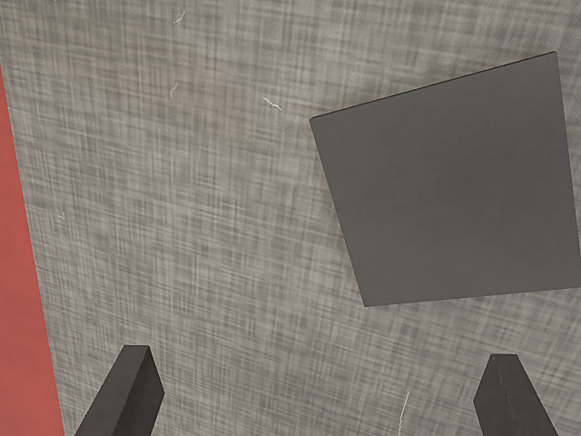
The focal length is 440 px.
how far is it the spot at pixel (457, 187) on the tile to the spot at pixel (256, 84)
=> Approximately 7.9 cm.
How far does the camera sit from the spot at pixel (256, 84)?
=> Approximately 16 cm.
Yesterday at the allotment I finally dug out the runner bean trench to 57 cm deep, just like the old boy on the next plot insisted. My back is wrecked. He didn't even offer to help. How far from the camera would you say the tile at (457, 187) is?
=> Approximately 14.4 cm.
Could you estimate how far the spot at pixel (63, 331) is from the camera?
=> Approximately 25.6 cm.
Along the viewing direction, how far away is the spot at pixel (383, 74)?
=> Approximately 14.3 cm.
